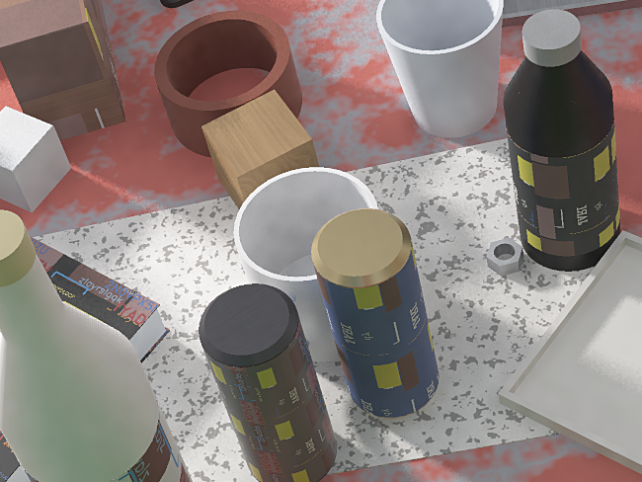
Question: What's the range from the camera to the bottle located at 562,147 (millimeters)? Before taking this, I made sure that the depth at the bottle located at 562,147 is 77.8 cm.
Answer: I'll go with the given 778 mm.

